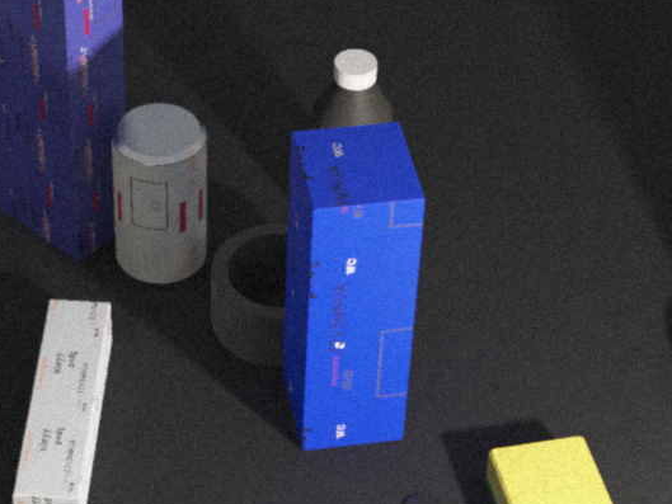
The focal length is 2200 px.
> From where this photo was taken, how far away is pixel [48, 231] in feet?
5.3
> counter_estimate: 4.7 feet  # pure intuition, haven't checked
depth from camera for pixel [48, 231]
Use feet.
5.3
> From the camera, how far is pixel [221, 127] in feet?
5.7
